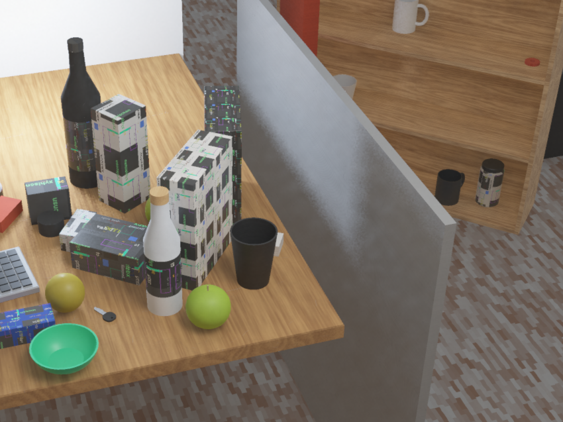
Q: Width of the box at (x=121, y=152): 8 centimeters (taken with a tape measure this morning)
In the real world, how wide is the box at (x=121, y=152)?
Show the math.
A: True size = 8.0 cm (from the question)
So the width is 8.0 cm.
